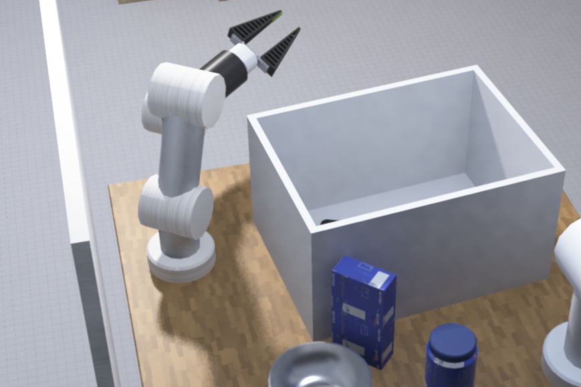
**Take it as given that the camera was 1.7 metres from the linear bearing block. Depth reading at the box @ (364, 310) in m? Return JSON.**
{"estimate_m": 1.8}

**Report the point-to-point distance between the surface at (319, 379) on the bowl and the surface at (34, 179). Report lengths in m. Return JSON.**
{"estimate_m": 2}

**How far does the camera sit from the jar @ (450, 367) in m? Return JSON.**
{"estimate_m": 1.7}

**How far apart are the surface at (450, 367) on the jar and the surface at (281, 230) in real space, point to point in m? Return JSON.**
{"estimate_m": 0.4}

